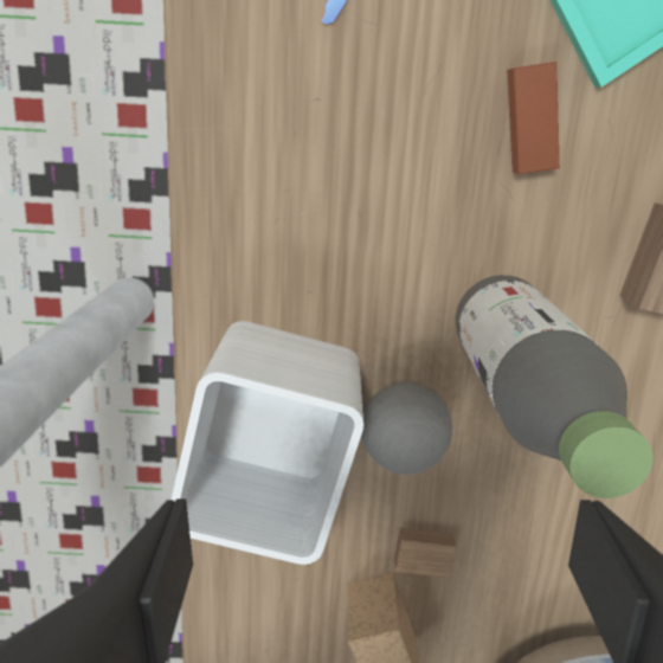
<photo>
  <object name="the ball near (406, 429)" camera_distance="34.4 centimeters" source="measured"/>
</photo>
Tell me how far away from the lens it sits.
34.4 centimeters
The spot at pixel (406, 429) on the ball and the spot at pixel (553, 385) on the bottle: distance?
roughly 11.3 centimeters
